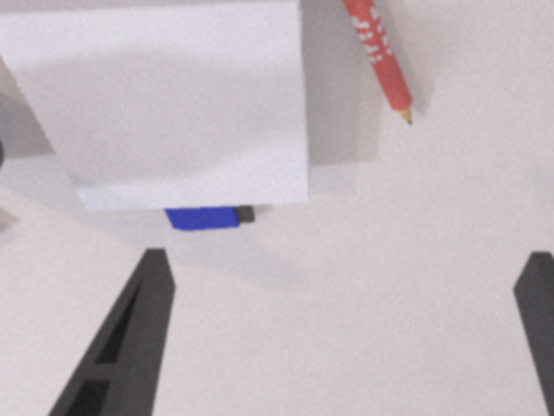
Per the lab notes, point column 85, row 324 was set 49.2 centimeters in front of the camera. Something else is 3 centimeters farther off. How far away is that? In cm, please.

52.2 centimeters

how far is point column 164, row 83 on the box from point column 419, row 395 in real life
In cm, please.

52.4 centimeters

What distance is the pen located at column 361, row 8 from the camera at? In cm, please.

23.8 centimeters

